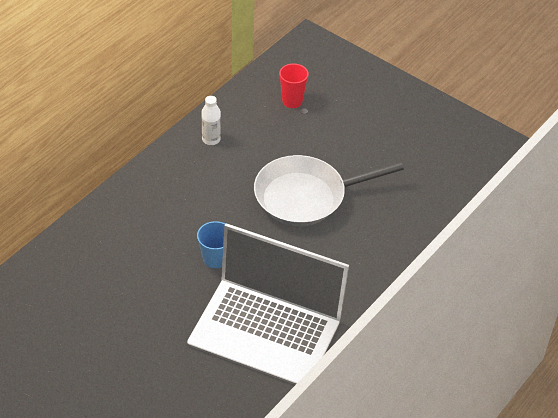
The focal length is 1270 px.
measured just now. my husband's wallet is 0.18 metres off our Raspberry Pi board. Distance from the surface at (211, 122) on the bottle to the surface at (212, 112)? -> 0.03 metres
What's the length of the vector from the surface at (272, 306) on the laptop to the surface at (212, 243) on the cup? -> 0.25 metres
